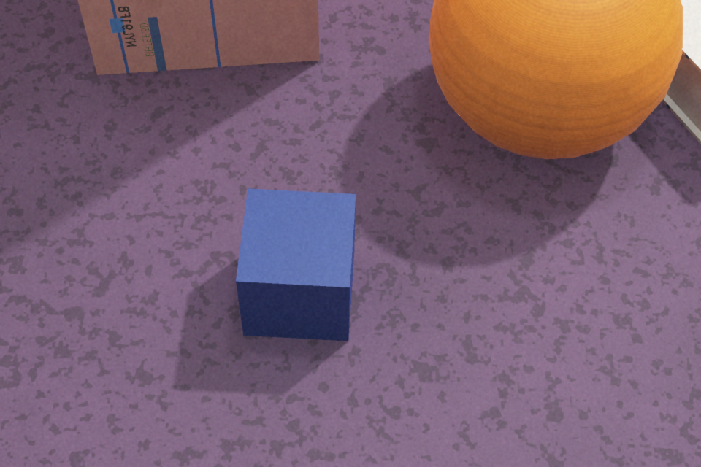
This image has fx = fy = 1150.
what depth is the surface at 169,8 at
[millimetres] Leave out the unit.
304

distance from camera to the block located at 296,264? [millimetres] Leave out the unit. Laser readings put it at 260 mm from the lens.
260

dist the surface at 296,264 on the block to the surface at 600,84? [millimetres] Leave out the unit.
82

